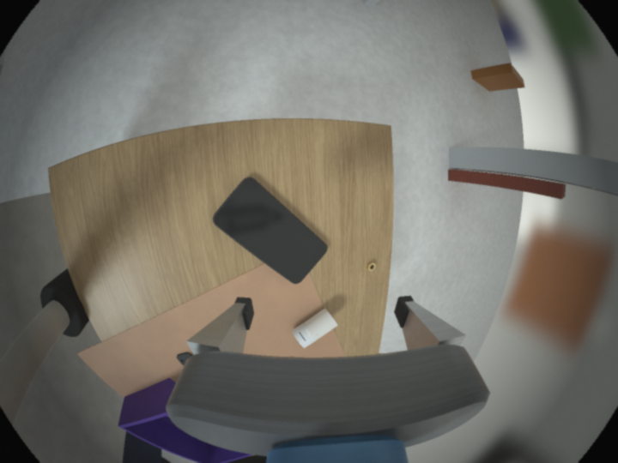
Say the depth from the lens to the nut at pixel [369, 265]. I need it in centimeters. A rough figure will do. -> Depth: 33 centimeters.
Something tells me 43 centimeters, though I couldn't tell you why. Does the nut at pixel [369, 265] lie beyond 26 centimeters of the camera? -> yes
